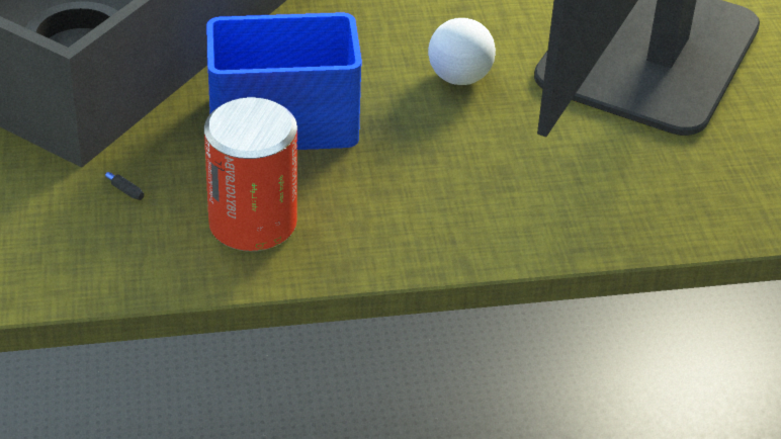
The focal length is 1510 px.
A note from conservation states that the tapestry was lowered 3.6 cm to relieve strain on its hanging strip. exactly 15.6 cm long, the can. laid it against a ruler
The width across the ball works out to 7.7 cm.
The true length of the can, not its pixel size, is 15.6 cm.
